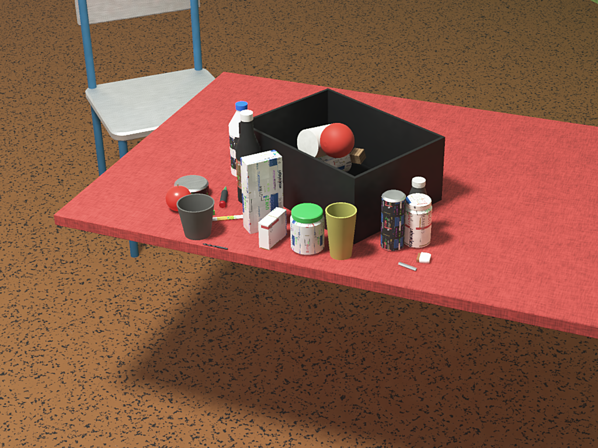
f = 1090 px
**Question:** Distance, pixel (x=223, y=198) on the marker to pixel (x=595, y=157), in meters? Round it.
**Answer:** around 1 metre

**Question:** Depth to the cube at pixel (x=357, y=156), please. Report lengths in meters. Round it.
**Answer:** around 2.7 metres

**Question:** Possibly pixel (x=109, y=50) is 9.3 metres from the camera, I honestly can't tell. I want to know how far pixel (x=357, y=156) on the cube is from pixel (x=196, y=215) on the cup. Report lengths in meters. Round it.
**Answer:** around 0.5 metres

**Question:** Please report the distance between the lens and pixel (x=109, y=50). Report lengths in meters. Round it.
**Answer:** around 5.3 metres

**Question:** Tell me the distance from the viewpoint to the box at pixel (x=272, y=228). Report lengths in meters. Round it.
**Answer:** around 2.5 metres

